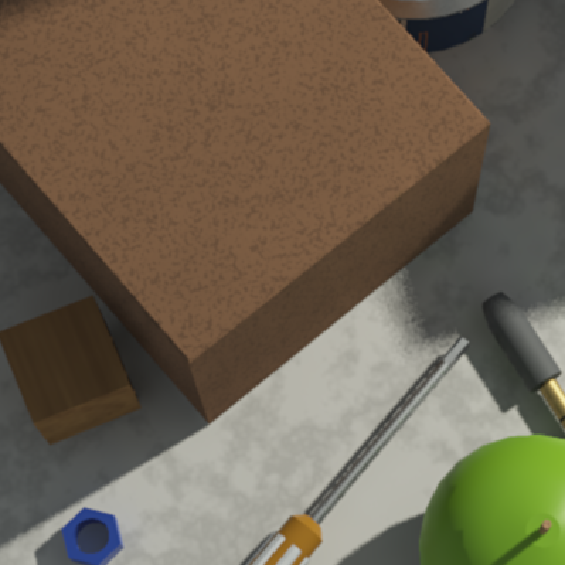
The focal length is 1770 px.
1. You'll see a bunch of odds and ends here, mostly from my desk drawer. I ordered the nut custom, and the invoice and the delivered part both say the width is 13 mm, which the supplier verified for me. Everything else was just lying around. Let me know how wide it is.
13 mm
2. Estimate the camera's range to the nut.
388 mm
